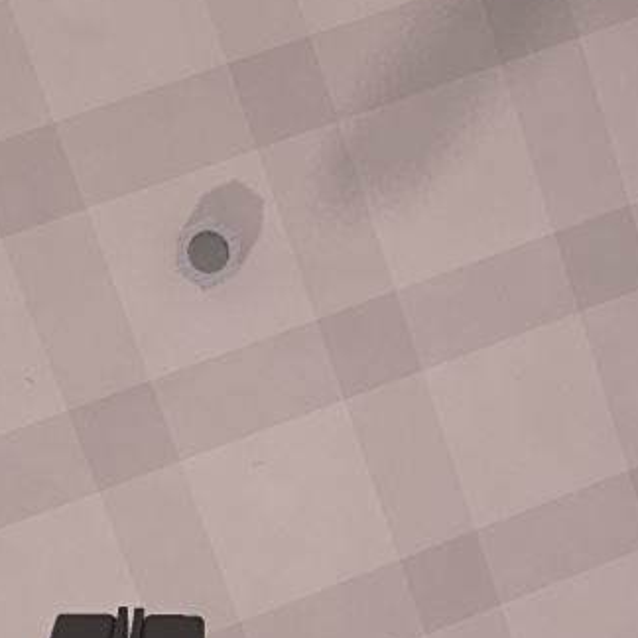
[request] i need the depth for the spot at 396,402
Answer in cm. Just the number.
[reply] 16.8
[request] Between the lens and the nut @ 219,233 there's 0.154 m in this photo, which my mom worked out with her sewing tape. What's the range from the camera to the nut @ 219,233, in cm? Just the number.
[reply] 15.4
